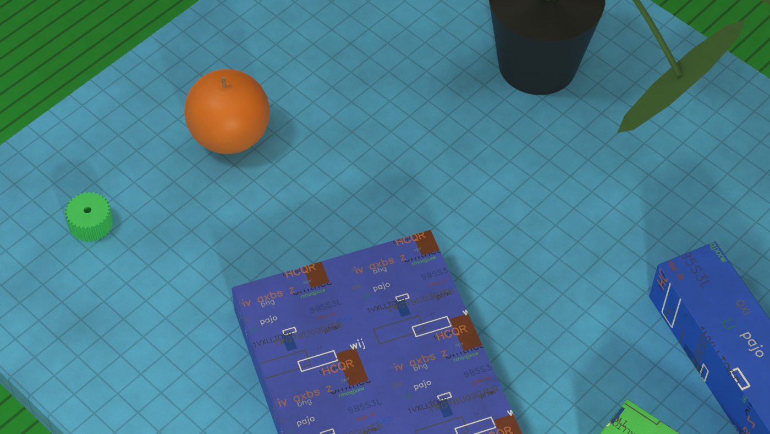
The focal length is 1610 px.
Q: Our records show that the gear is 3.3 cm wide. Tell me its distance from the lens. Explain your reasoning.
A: Real span = 3.3 cm (from the question)
Edge pixels: (67, 222), (110, 211)
Apparent span = √((110 − 67)² + (222 − 211)²) = 44 px
Distance from the camera = focal length × real span / apparent span = 1610 × 3.3 / 44 = 120.8 cm
